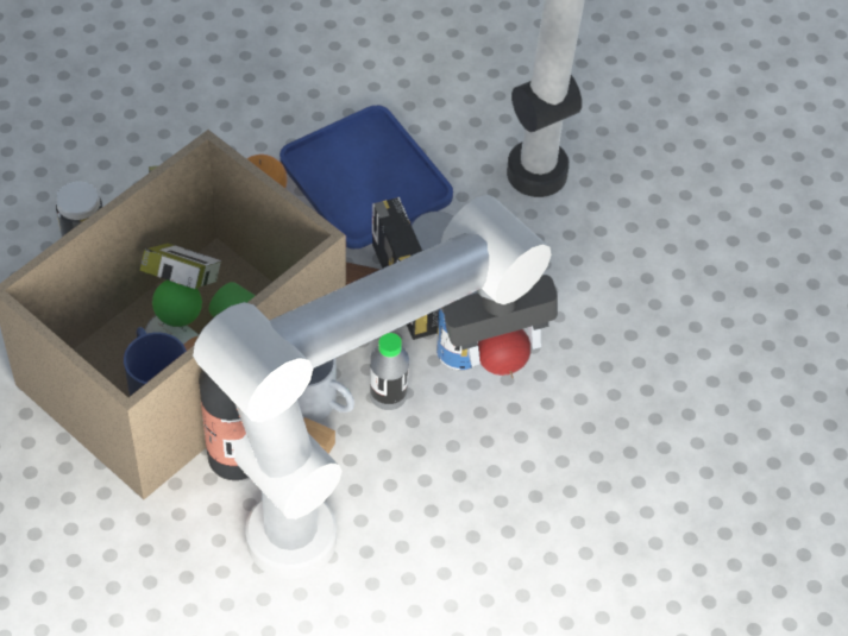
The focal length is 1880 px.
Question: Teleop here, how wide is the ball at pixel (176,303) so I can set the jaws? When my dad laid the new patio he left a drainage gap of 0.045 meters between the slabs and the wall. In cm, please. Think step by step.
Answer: Depth ≈ 253.2 cm
Edges: (152, 298), (198, 311)
Span in the image = sqrt((198 - 152)^2 + (311 - 298)^2) = 48 px
Actual span = depth * span in the image / focal length = 253.2 * 48 / 1880 = 6.5 cm
